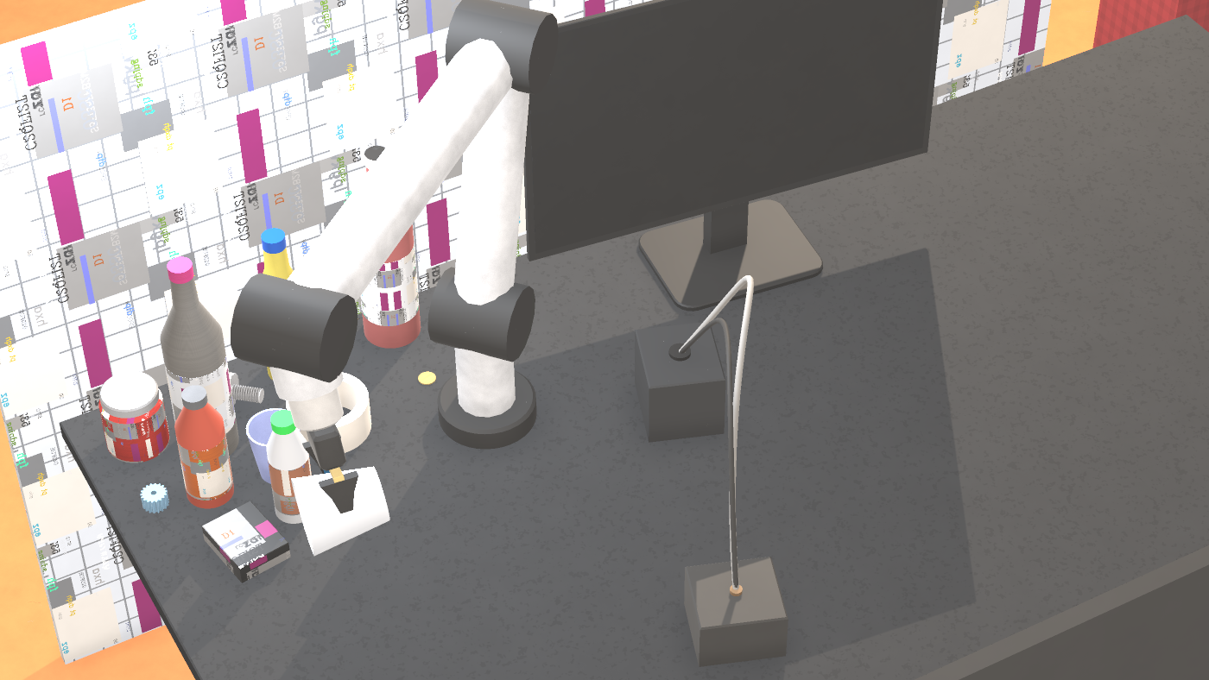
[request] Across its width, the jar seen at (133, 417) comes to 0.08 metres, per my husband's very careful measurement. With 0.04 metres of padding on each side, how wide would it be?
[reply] That comes to 0.16 metres.
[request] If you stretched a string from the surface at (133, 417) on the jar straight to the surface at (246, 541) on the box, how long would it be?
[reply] I get 0.23 metres.
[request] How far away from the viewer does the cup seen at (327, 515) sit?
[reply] 2.76 metres.
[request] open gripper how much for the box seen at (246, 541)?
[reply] 0.08 metres wide.
